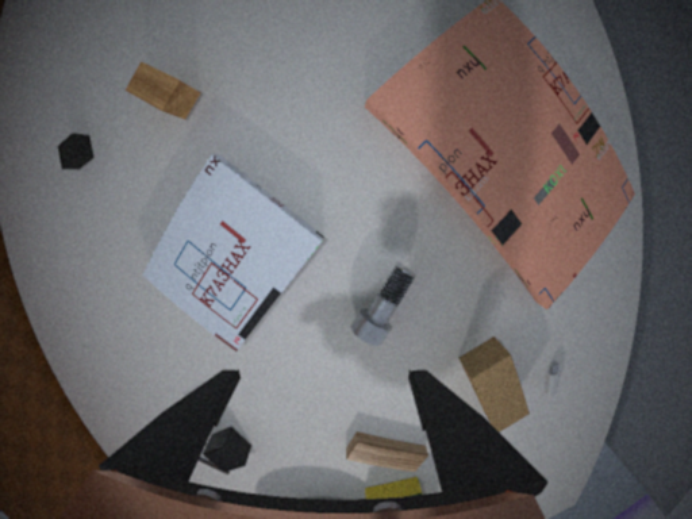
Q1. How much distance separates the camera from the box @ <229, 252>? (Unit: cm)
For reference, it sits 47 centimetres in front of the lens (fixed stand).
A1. 47 centimetres

